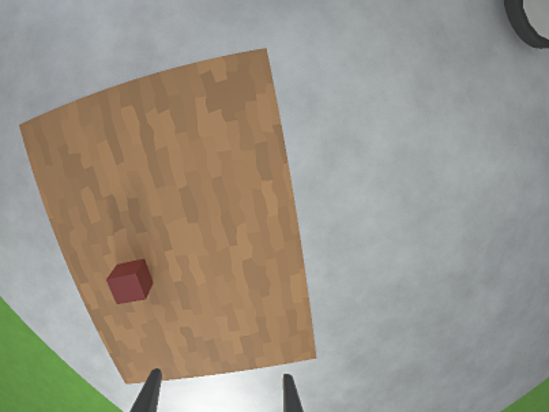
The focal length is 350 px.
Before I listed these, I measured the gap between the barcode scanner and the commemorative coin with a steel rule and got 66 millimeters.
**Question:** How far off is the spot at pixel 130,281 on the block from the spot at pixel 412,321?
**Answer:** 328 millimeters.

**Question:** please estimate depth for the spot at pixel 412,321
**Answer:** 392 millimeters.

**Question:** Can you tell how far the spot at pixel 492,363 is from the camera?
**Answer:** 434 millimeters.

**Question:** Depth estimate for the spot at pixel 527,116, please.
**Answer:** 326 millimeters.

